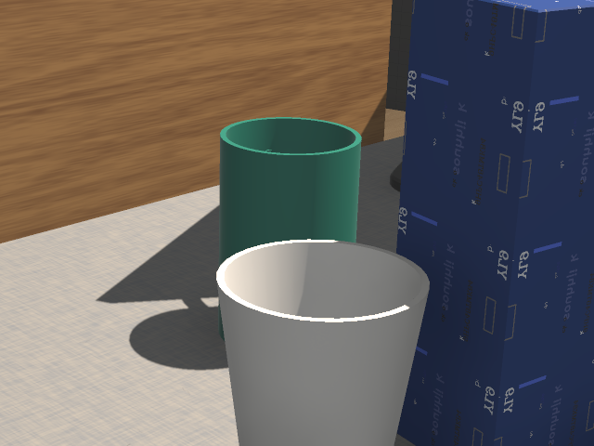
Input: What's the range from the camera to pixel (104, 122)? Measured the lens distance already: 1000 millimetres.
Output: 1000 millimetres
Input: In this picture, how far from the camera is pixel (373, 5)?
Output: 1216 millimetres
